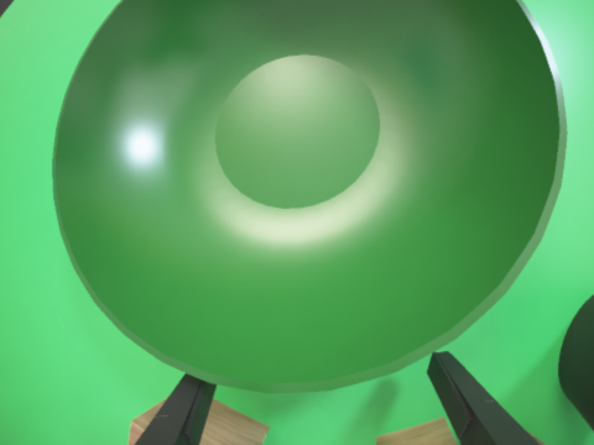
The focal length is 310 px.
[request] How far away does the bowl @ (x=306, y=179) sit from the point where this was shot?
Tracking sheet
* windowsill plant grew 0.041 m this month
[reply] The depth is 0.132 m.
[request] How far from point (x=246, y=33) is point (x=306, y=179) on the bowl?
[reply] Roughly 0.087 m.
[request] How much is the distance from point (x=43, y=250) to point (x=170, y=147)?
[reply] It's about 0.145 m.
